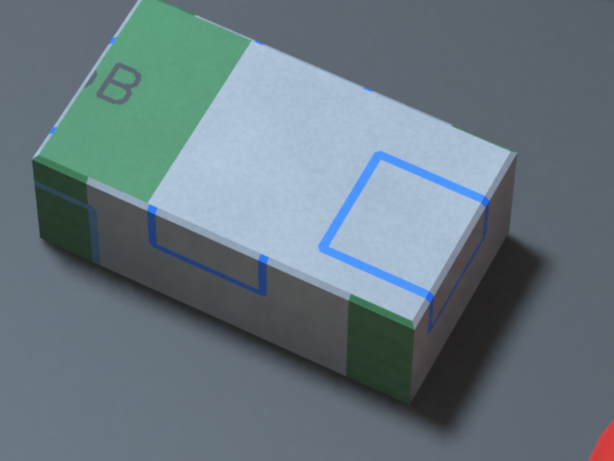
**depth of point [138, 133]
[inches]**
~21.5 inches

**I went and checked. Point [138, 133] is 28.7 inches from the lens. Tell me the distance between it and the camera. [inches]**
28.7 inches

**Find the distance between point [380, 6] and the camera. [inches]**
~30.9 inches

